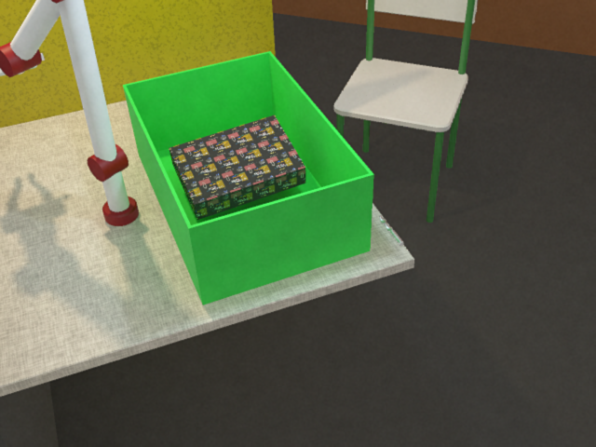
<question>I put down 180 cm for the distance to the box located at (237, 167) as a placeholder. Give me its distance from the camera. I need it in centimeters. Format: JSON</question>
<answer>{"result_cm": 165}</answer>
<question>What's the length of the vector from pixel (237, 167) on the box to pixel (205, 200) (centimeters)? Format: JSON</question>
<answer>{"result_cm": 12}</answer>
